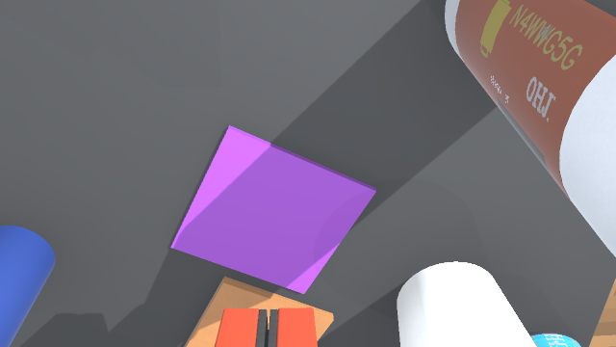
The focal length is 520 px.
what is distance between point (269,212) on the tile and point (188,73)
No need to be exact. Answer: about 0.07 m
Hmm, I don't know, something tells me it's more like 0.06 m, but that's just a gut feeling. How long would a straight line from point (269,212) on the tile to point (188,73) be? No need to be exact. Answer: about 0.07 m
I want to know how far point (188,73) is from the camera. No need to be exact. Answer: about 0.2 m
